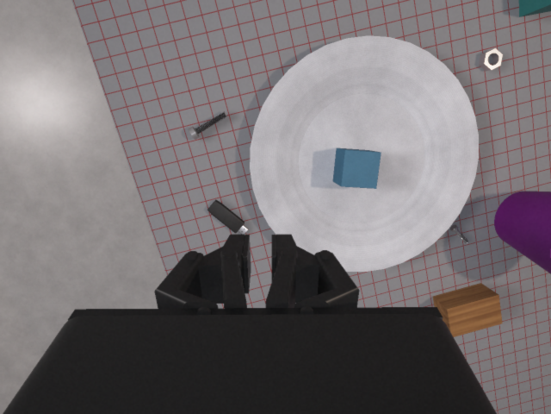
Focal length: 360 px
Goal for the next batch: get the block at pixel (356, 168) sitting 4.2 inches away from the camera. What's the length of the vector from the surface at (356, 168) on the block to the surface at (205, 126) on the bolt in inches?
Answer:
5.5 inches
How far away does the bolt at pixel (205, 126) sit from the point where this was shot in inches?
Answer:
12.7 inches
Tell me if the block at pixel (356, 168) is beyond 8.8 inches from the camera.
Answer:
yes
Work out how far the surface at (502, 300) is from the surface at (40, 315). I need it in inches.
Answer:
59.2 inches
